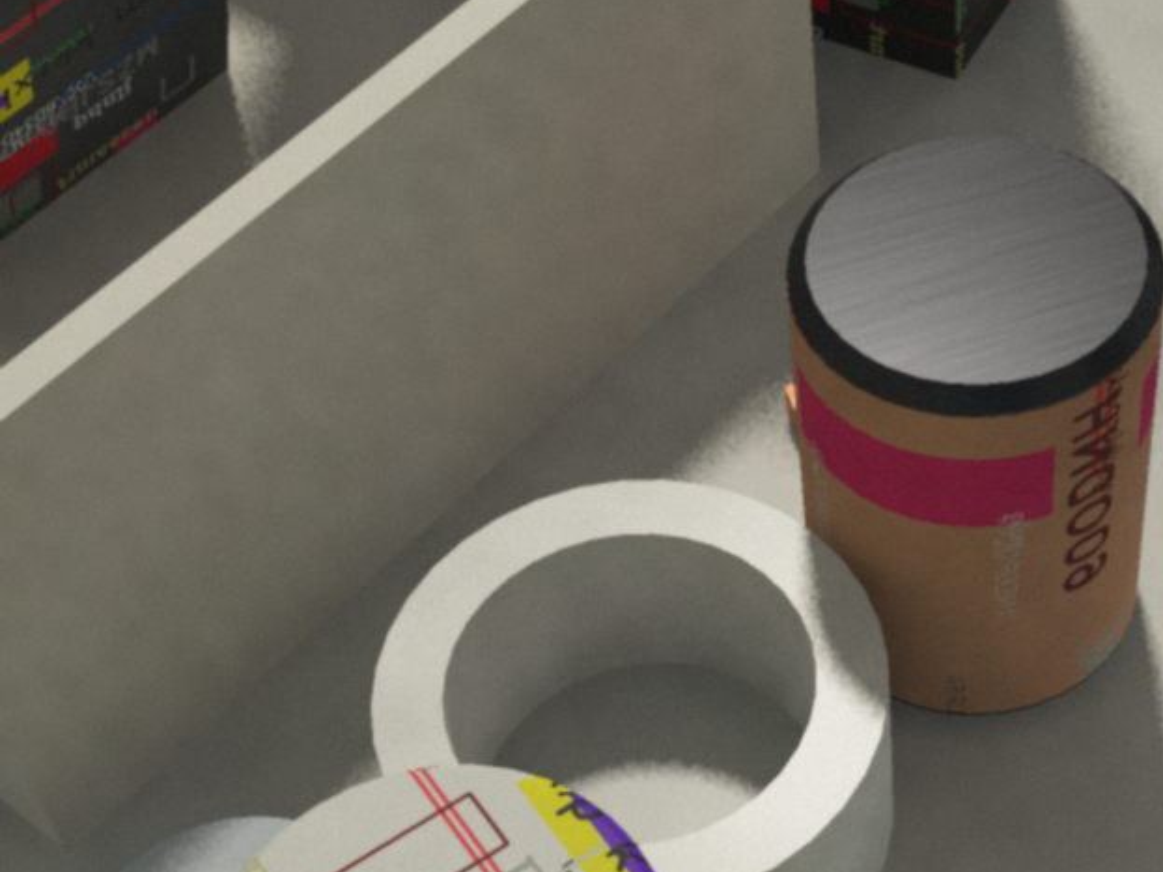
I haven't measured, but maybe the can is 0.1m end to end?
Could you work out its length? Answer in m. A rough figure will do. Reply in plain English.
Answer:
The span of the can along its longest direction is 0.13m.
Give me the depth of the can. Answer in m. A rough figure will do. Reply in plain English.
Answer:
The distance from the camera to the can is 0.47m.
